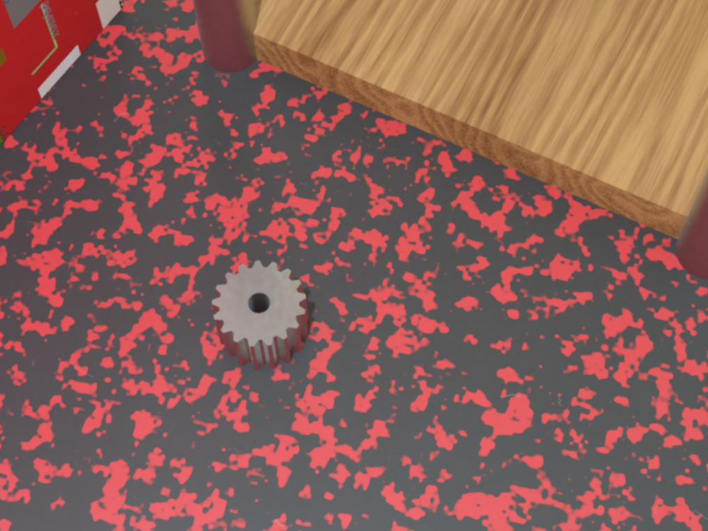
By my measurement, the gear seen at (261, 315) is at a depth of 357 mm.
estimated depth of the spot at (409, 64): 393 mm.
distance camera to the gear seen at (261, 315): 357 mm.
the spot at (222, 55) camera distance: 401 mm.
